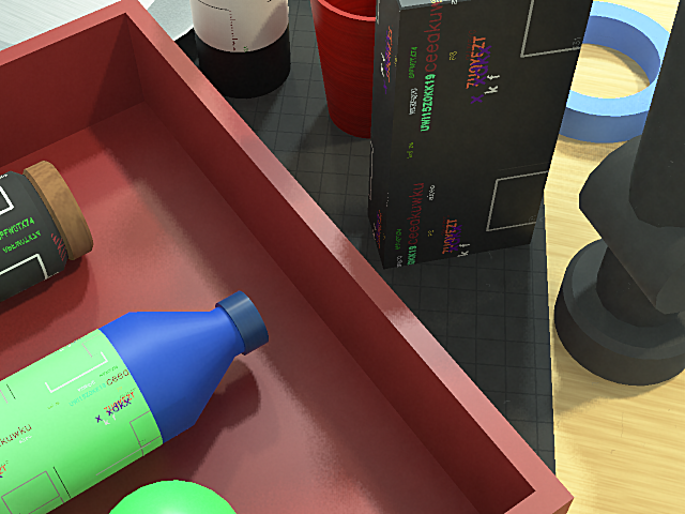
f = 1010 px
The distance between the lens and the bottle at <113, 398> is 45.2 cm.
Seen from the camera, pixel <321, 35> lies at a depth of 57.1 cm.
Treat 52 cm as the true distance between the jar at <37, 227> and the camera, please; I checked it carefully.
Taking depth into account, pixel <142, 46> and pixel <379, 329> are 23.4 cm apart.
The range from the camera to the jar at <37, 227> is 52 cm.
